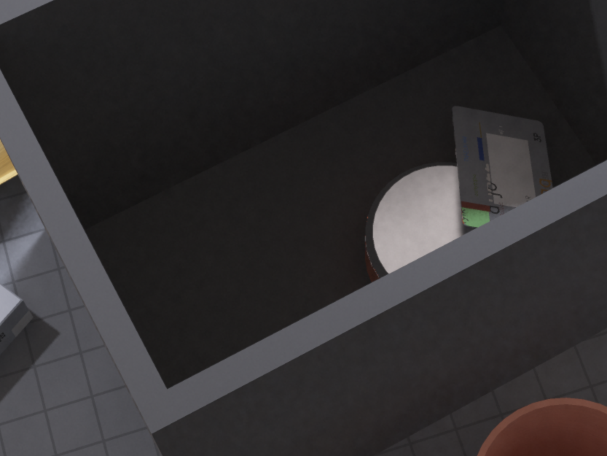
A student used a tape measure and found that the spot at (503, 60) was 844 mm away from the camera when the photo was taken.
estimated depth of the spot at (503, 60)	844 mm
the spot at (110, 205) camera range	801 mm
